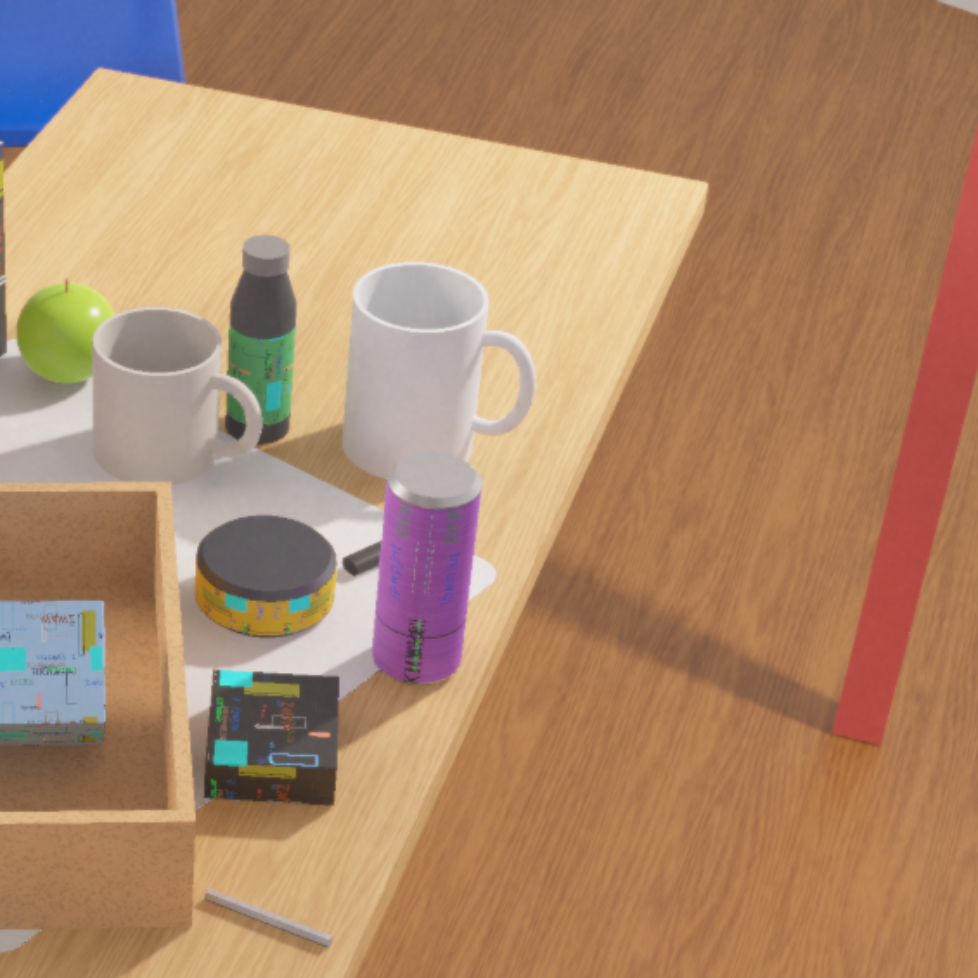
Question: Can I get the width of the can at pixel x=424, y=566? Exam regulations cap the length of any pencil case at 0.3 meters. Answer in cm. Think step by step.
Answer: Depth ≈ 147.4 cm
Endpoints: (379, 563), (472, 573)
Span in pixels = √((472 − 379)² + (573 − 563)²) = 94 px
Focal length ≈ 2600 px
Real span = depth × span in pixels / focal length = 147.4 × 94 / 2600 = 5.3 cm
